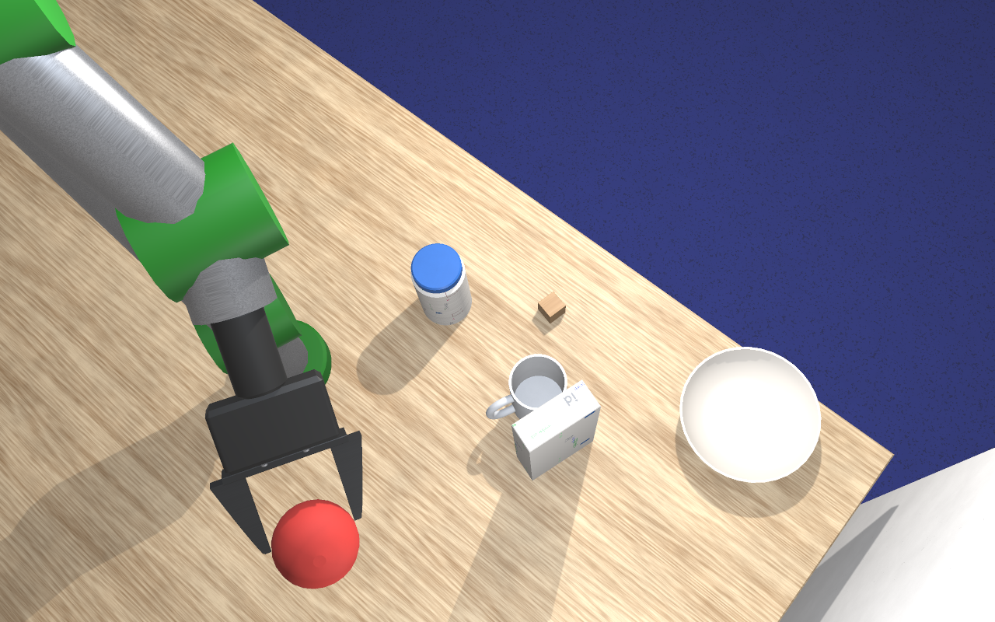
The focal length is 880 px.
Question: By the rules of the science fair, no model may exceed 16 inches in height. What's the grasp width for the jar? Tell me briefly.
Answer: The width across the jar works out to 2.5 inches.

